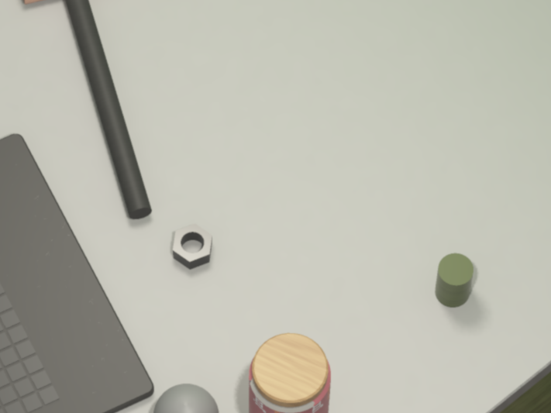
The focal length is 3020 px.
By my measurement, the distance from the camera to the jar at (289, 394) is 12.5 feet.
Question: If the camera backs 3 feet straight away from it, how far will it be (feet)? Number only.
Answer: 15.5

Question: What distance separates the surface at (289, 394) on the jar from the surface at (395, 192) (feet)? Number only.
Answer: 1.5

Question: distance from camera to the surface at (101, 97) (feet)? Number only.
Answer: 13.7

